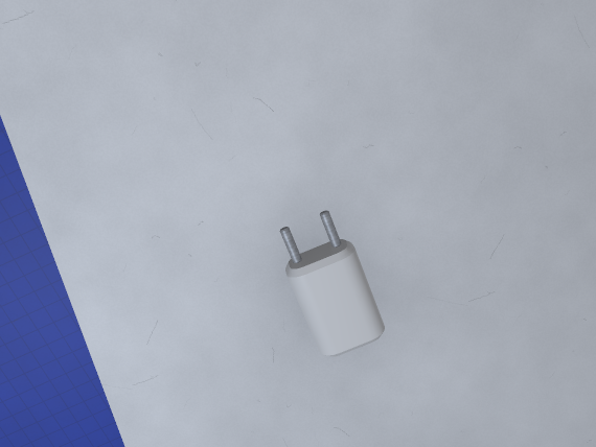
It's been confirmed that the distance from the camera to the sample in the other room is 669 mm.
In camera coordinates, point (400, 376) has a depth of 273 mm.
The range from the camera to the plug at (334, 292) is 232 mm.
